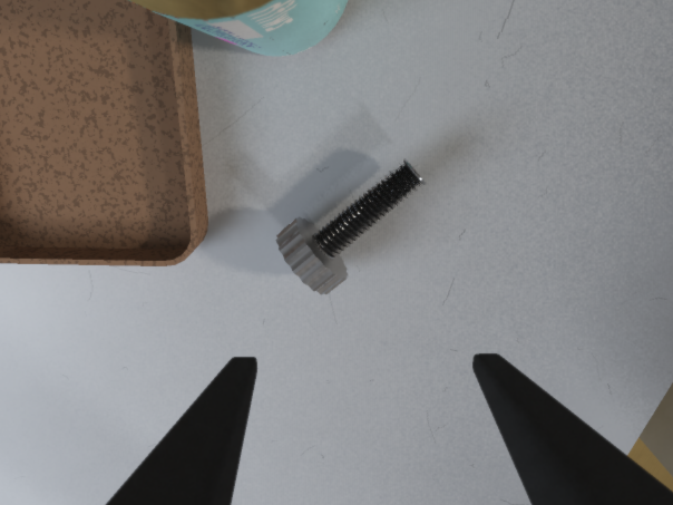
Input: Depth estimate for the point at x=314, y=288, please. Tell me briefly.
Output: About 19.9 centimeters from the camera.
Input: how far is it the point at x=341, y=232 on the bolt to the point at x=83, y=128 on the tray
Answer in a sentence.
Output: I get 13.5 centimeters.
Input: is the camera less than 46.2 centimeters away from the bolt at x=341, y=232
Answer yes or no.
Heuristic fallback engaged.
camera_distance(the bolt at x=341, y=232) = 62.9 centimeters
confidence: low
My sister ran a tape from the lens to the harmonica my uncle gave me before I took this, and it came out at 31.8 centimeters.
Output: yes
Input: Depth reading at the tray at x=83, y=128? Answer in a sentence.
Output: It's about 20.7 centimeters away.
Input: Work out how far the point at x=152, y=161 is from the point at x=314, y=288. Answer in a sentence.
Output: I get 10.3 centimeters.
